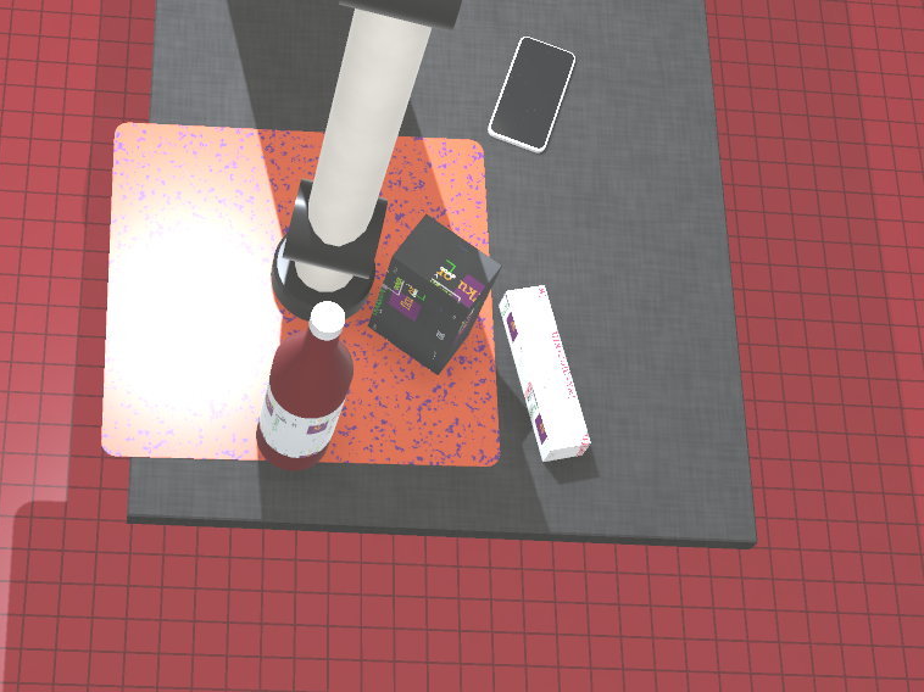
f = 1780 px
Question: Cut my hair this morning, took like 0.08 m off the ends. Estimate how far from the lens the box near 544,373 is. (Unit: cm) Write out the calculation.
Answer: Physical size ≈ 5.1 cm
Edge pixels: (520, 380), (567, 366)
Apparent size = sqrt((567 - 520)^2 + (380 - 366)^2) = 49 px
Depth = focal length * physical size / apparent size = 1780 * 5.1 / 49 = 185.3 cm
